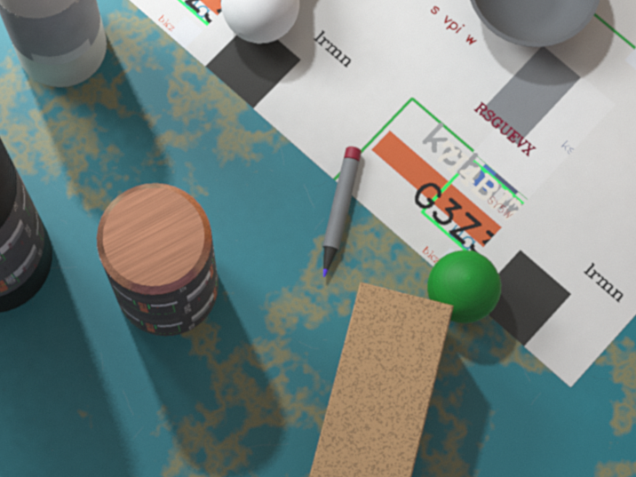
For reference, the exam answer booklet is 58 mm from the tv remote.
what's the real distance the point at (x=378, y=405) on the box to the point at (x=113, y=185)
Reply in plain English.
Looks like 239 mm.

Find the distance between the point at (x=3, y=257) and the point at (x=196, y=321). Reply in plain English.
Estimated: 141 mm.

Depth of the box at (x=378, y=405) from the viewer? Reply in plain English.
Depth: 970 mm.

